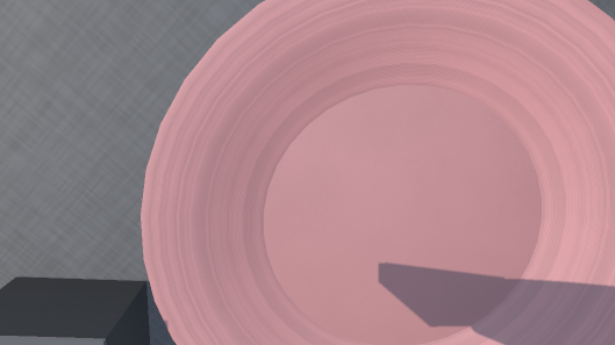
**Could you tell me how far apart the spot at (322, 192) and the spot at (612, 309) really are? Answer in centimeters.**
approx. 13.4cm

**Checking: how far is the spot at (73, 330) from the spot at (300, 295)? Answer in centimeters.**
approx. 9.3cm

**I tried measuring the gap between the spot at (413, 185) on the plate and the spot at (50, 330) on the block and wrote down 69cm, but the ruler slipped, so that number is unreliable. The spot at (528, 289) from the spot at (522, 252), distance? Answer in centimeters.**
approx. 1.8cm

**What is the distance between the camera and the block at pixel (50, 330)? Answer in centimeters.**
approx. 17.1cm

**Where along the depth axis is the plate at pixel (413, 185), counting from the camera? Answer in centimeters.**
approx. 19.4cm

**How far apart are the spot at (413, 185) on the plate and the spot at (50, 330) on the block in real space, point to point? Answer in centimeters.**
approx. 15.4cm

